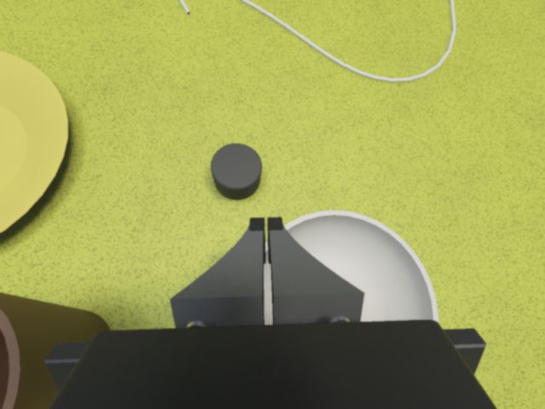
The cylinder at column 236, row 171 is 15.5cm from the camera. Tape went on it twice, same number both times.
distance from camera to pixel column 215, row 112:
18.6cm
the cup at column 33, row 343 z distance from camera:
8cm
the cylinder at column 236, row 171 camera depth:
15.5cm
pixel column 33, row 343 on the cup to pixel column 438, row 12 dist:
30.6cm
